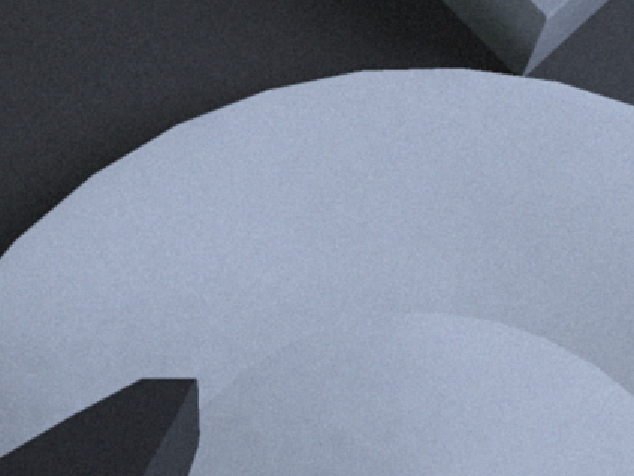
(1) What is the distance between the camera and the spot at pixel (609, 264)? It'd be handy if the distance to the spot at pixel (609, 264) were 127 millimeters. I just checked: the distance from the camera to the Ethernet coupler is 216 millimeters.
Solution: 166 millimeters
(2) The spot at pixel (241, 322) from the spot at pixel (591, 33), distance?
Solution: 87 millimeters
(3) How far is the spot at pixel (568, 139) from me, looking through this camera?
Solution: 163 millimeters
